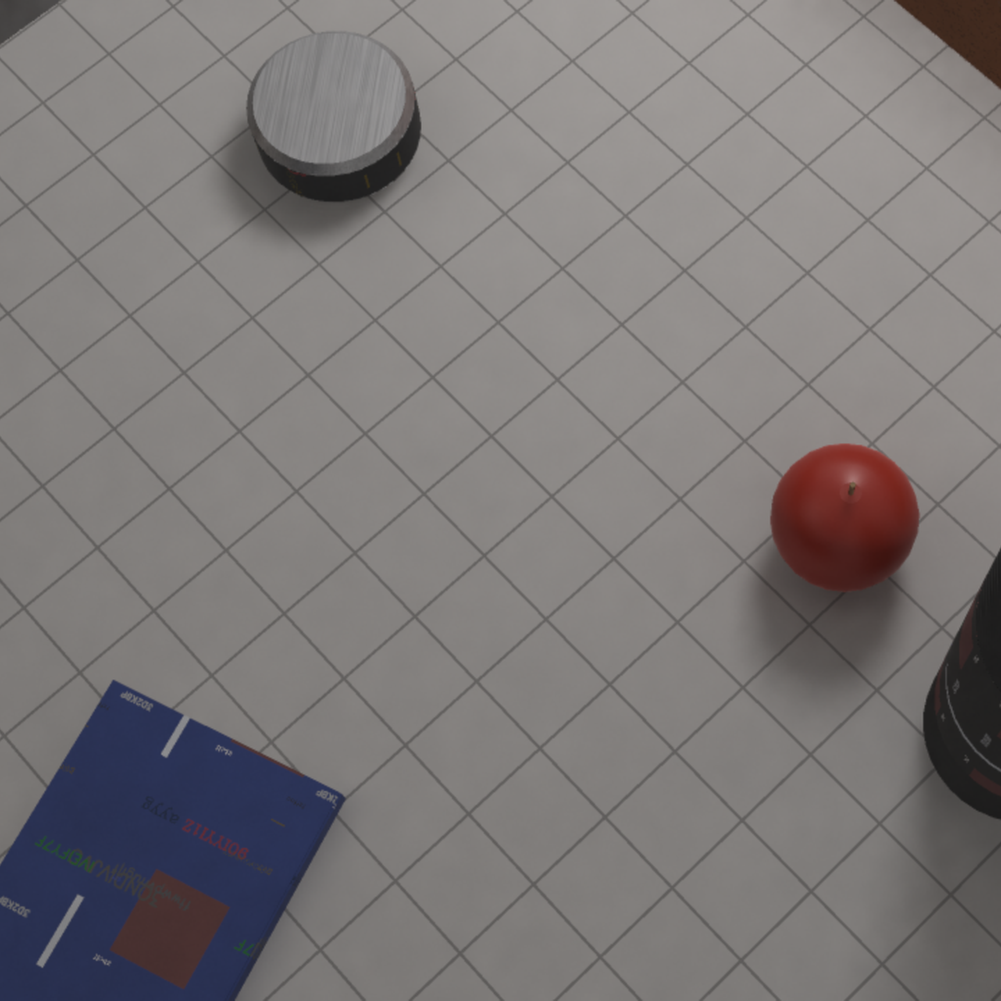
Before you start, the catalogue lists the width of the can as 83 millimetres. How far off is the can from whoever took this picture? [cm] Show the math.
Physical size ~ 8.3 cm (as stated)
Edge pixels: (256, 142), (413, 90)
Size in pixels = sqrt((413 - 256)**2 + (142 - 90)**2) = 165 px
Focal length ~ 1840 px
Distance = focal length * physical size / size in pixels = 1840 * 8.3 / 165 = 92.6 cm
